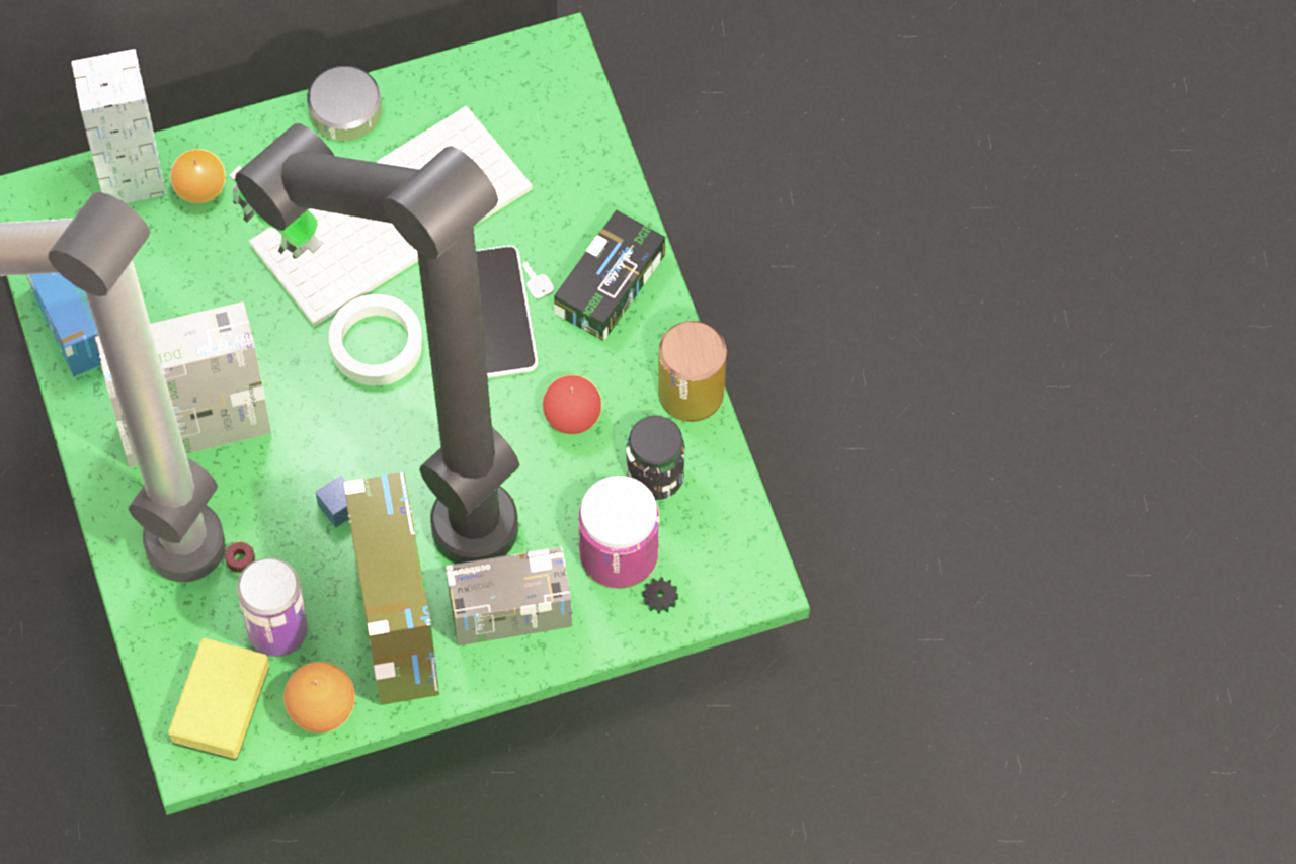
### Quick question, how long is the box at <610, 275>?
14 centimeters.

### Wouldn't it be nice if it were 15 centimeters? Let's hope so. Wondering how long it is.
14 centimeters.

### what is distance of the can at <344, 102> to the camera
438 centimeters.

